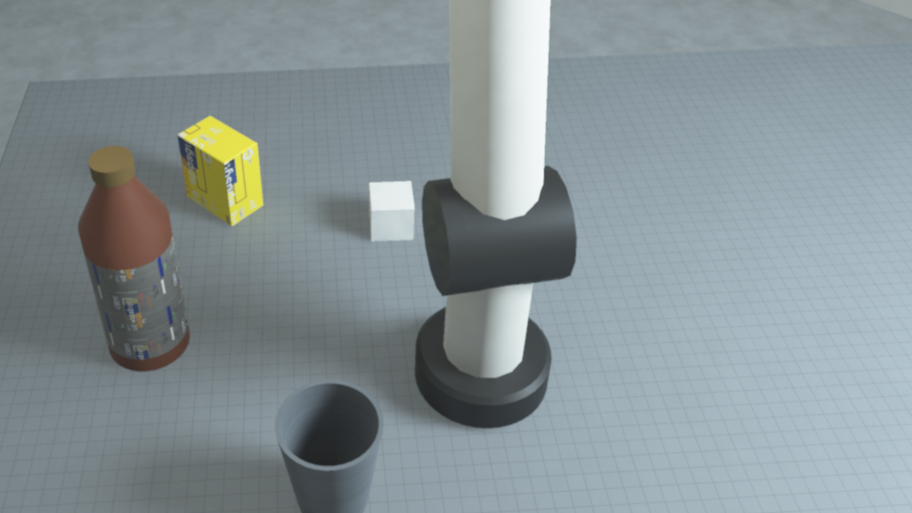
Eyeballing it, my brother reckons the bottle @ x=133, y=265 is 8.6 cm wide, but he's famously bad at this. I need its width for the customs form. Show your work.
Distance ≈ 70.2 cm
Edges: (88, 268), (175, 247)
Size in the image = √((175 - 88)² + (268 - 247)²) = 89 px
Focal length ≈ 970 px
Real size = distance × size in the image / focal length = 70.2 × 89 / 970 = 6.4 cm
